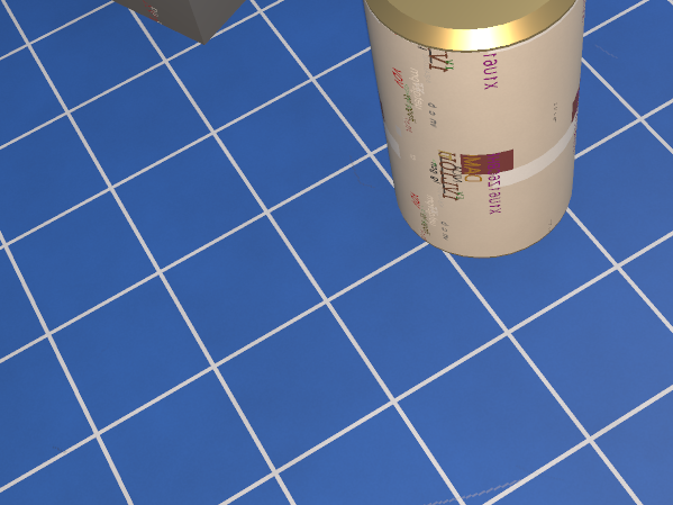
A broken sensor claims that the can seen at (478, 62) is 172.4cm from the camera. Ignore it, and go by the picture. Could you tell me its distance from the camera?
31.4cm
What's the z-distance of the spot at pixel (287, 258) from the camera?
42.3cm
